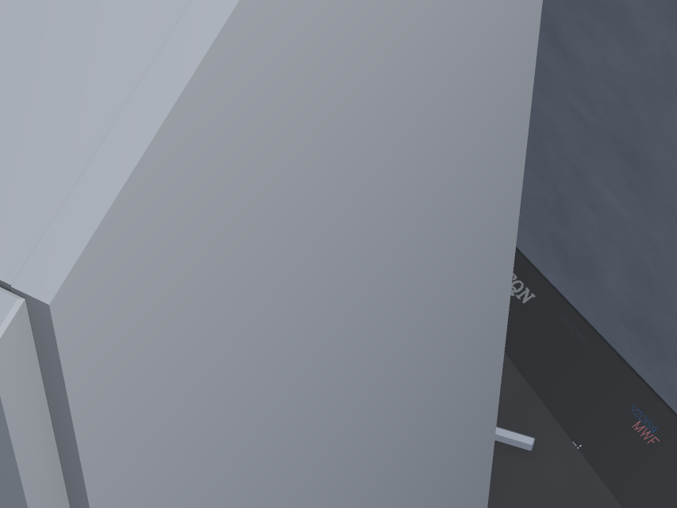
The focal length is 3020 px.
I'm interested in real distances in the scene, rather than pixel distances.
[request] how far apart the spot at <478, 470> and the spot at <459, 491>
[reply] ~0.024 meters
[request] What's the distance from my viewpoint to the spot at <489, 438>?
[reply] ~1.237 meters
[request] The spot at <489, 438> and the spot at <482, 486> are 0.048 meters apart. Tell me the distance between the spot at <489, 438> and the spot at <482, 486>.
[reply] 0.048 meters
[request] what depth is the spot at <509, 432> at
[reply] ~1.388 meters
